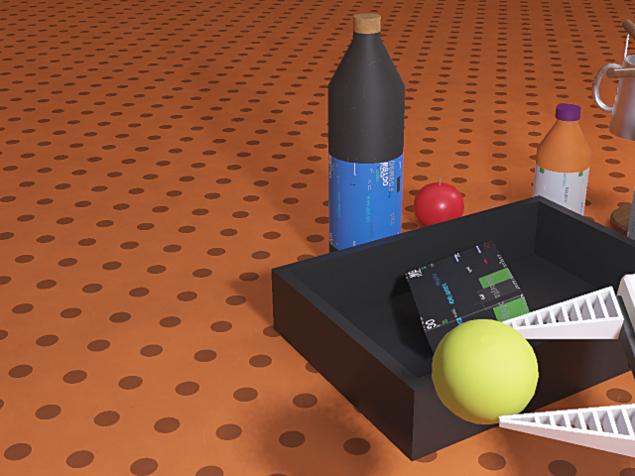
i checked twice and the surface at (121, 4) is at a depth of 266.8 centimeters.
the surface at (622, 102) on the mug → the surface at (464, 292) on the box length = 47.3 centimeters.
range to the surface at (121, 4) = 266.8 centimeters.
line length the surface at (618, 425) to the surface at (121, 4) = 238.5 centimeters.
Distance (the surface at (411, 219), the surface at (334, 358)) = 41.7 centimeters.
